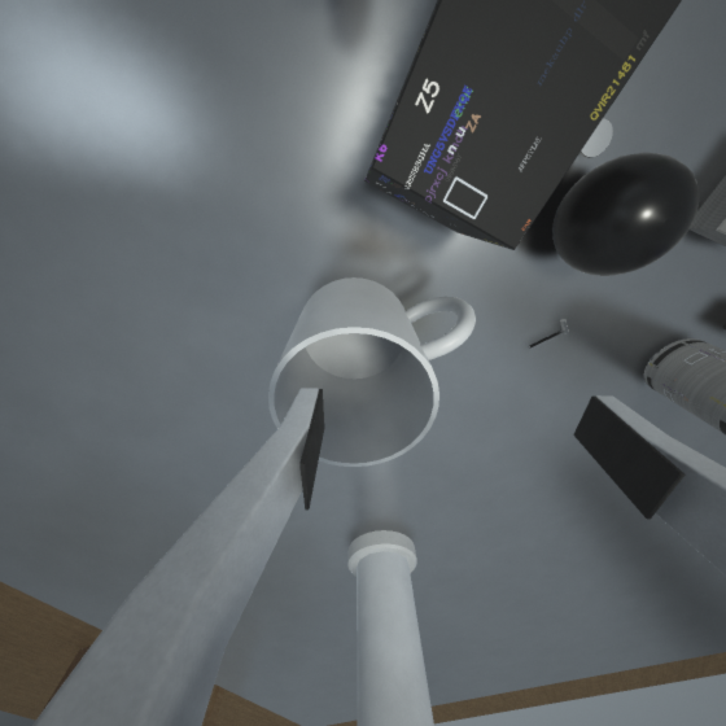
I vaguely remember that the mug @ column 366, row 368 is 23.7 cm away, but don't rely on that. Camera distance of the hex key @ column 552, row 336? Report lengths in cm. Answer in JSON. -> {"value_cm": 25.2}
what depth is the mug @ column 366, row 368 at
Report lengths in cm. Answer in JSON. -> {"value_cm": 26.1}
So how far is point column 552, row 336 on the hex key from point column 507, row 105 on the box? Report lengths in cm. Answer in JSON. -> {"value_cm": 19.1}
